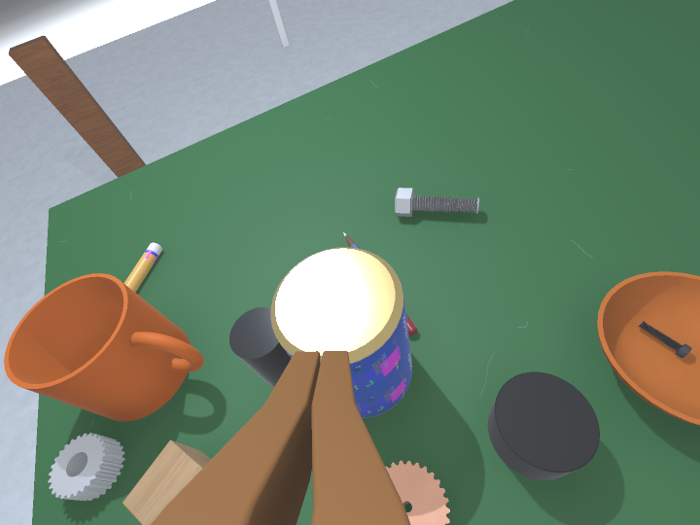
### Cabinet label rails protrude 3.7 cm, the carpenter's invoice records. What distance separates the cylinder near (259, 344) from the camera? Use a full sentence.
The camera is separated from the cylinder near (259, 344) by 22.6 cm.

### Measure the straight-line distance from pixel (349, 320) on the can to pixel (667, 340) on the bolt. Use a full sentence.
The 3D distance between pixel (349, 320) on the can and pixel (667, 340) on the bolt comes to 22.3 cm.

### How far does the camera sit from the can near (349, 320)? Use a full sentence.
The z-distance from the camera to the can near (349, 320) is 19 cm.

